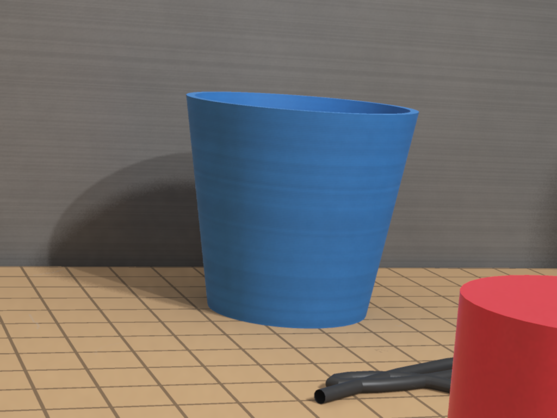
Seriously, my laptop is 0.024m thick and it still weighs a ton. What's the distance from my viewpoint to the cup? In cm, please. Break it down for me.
Real span ≈ 7.1 cm
Edge pixels: (197, 204), (390, 219)
Span in the image = √((390 - 197)² + (219 - 204)²) = 194 px
Focal length ≈ 1250 px
Distance from the camera = focal length × real span / span in the image = 1250 × 7.1 / 194 = 45.7 cm
